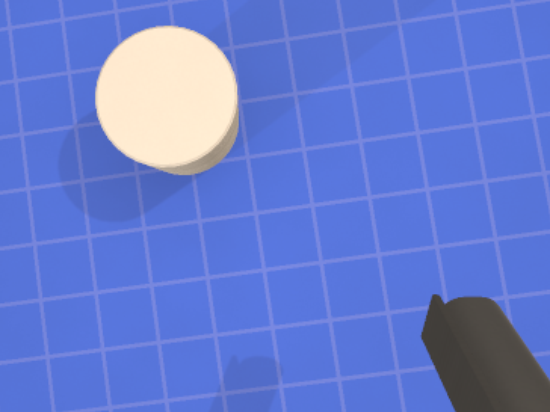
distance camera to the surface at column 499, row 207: 194 millimeters
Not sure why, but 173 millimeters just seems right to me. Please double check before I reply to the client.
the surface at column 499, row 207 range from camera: 194 millimeters
